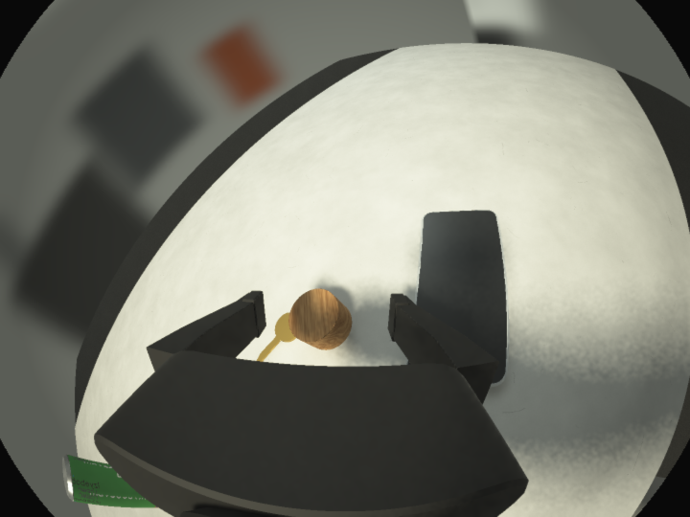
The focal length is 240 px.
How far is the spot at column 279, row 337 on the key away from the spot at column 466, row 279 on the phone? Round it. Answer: around 6 inches
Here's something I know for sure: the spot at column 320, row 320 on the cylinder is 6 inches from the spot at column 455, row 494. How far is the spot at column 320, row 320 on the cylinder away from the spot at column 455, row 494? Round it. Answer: 6 inches
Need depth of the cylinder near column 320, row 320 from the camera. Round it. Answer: around 7 inches
